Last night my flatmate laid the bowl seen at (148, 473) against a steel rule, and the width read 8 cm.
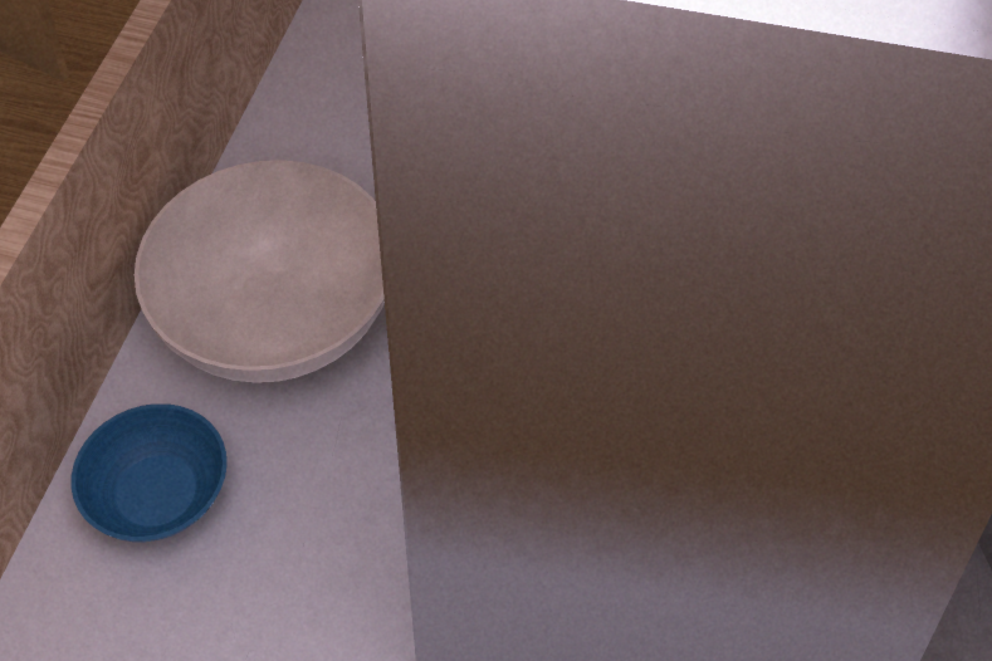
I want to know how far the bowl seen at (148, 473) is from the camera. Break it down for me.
Actual size: about 8.0 cm, as given
Endpoints: (77, 508), (220, 437)
Size in the image = sqrt((220 - 77)^2 + (508 - 437)^2) = 160 px
Focal length: about 1650 px
Depth = focal length * actual size / size in the image = 1650 * 8.0 / 160 = 82.5 cm
